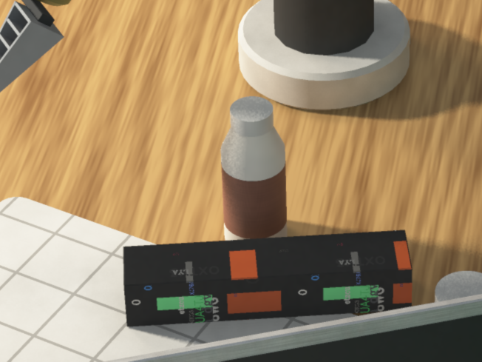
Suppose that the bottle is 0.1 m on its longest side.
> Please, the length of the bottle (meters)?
0.1 m
